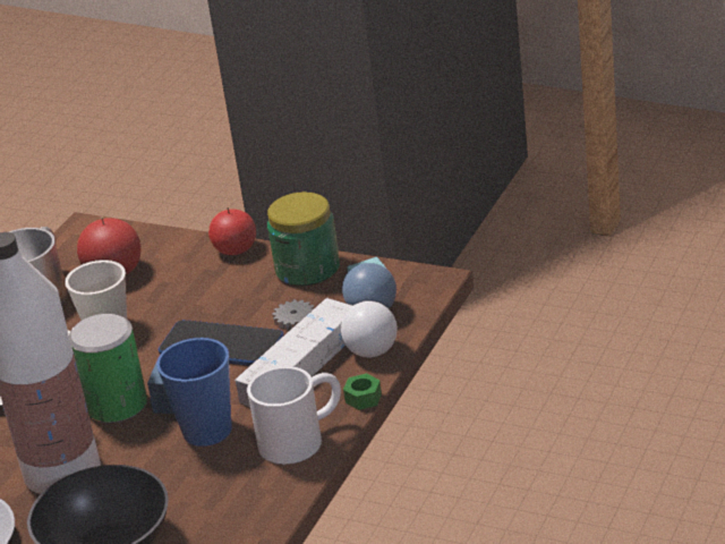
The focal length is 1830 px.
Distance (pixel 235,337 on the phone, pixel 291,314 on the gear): 0.08m
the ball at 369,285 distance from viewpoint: 2.22m
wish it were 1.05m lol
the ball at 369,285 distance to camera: 2.22m
